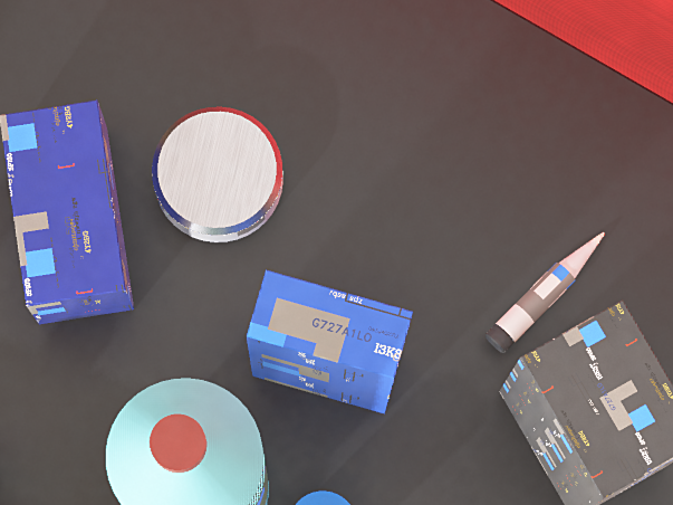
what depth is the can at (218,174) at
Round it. 5 feet
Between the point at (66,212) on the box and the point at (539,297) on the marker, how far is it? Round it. 1 foot
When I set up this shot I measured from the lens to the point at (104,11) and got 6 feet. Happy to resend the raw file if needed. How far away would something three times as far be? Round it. 18 feet
